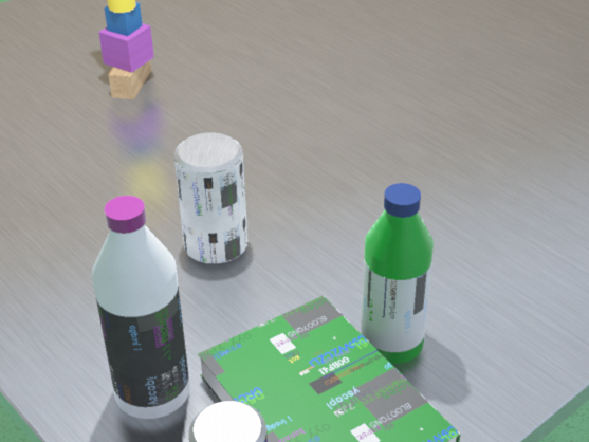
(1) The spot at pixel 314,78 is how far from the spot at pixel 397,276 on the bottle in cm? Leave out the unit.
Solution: 51.9
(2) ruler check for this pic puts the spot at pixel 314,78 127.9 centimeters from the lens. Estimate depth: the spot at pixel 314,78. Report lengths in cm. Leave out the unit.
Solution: 127.9
